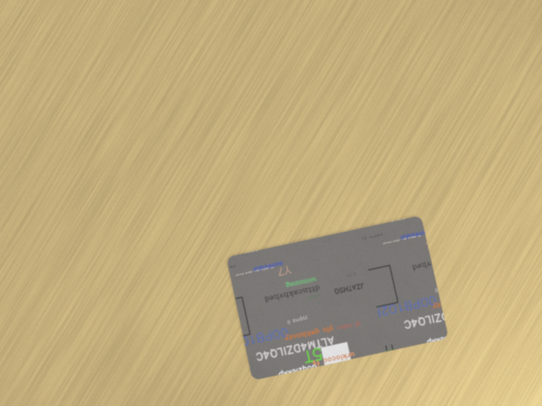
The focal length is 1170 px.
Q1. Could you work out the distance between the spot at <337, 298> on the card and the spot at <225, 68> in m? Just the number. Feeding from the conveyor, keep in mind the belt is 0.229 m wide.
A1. 0.111

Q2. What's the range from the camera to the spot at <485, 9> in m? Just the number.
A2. 0.513

